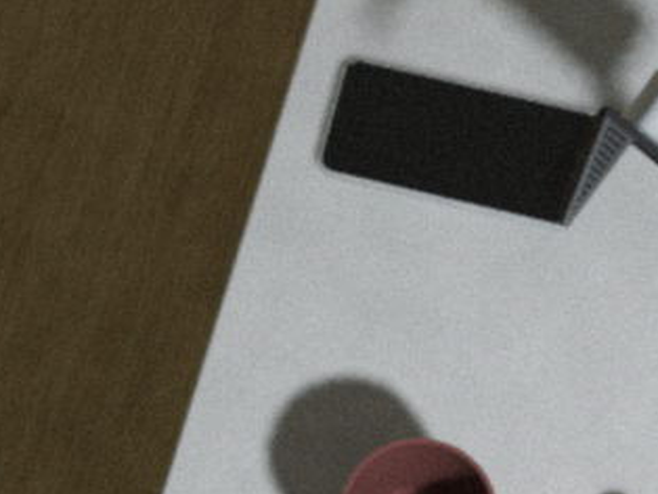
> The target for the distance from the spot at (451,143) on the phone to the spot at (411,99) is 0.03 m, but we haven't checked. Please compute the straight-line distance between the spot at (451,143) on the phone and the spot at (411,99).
It comes to 0.04 m.
